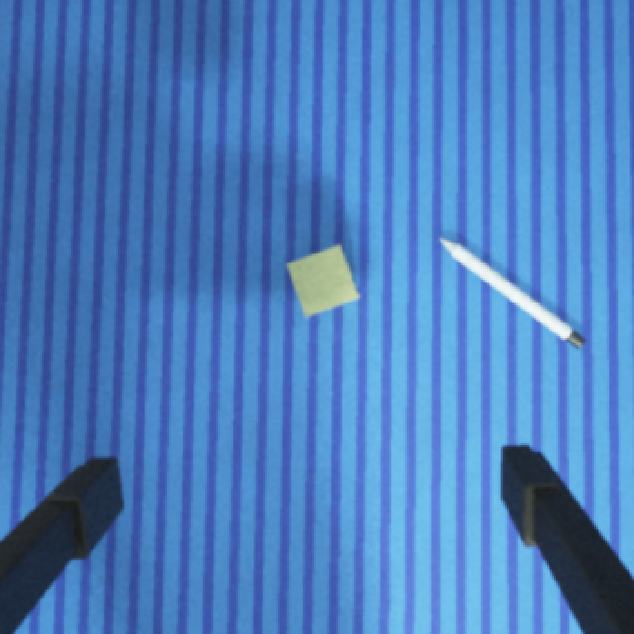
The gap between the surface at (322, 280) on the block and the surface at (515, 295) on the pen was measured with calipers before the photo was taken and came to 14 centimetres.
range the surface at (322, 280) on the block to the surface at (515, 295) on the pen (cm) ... 14
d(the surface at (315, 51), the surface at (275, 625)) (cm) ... 42.8
